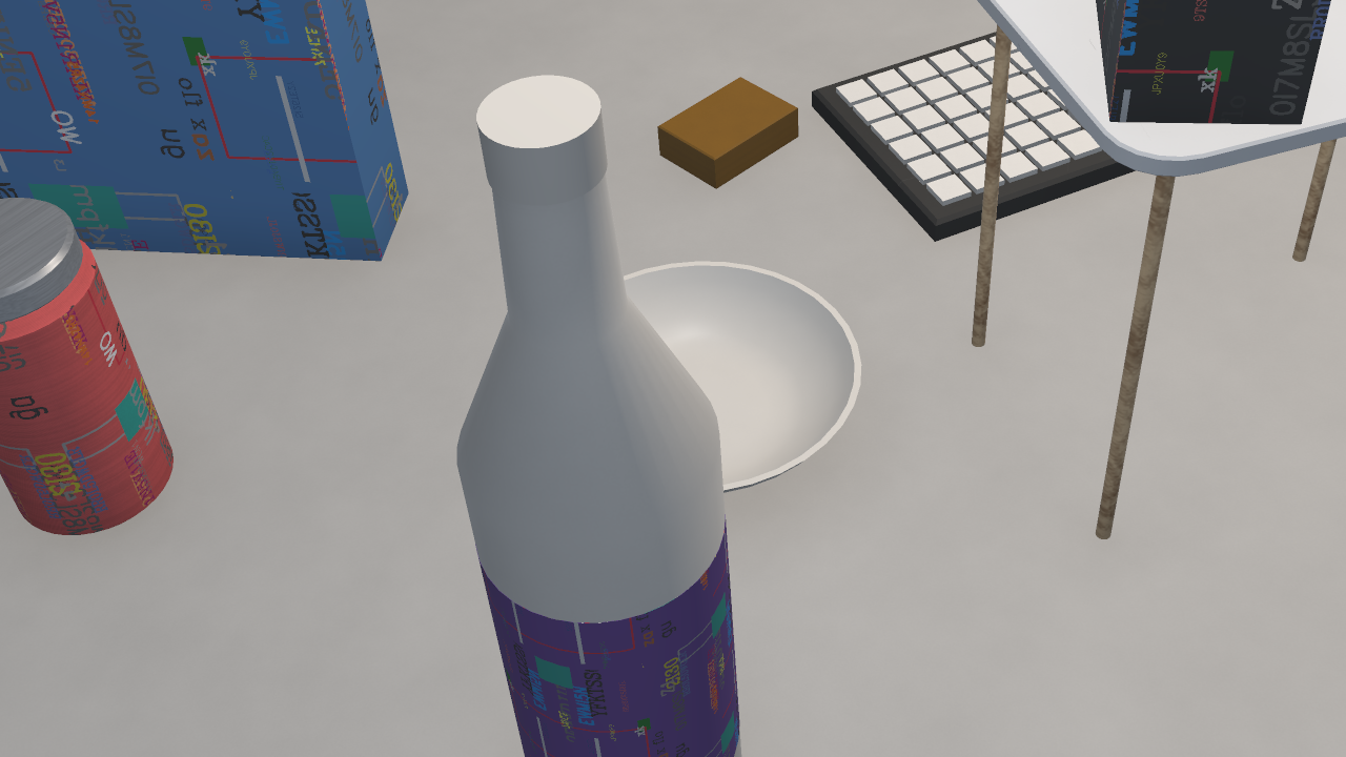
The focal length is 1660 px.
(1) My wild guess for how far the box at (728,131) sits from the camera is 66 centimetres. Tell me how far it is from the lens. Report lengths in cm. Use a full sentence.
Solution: Seen from the camera, the box at (728,131) lies at a depth of 86 centimetres.
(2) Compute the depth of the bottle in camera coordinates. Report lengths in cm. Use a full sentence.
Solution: Along the camera's viewing axis, the bottle is 44.4 centimetres out.
